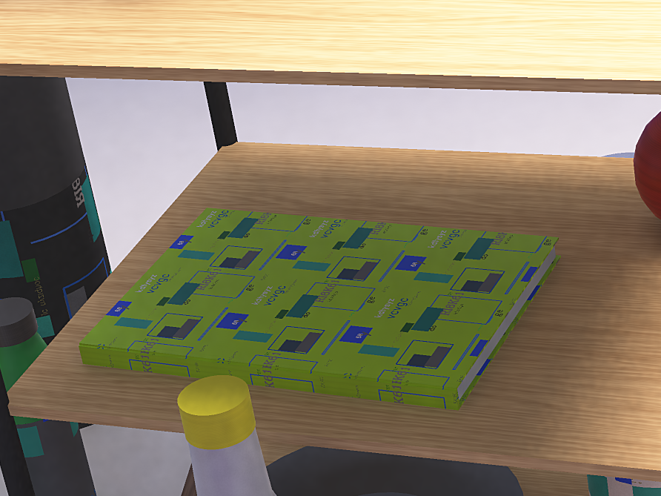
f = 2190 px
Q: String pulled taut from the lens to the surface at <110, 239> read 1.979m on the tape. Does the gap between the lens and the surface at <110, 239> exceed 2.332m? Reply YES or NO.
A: NO
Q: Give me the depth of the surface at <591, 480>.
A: about 1.359m
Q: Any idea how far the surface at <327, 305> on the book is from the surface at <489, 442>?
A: about 0.17m
